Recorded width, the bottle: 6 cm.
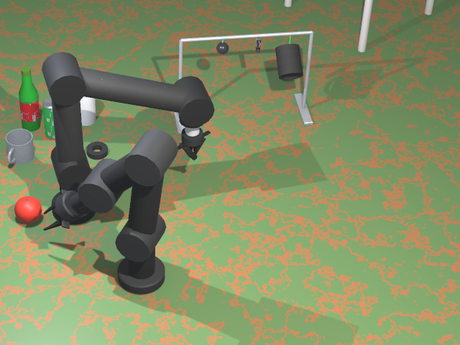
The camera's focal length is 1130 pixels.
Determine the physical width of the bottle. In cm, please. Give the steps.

Physical size ~ 6.0 cm (given)
So the width is 6.0 cm.
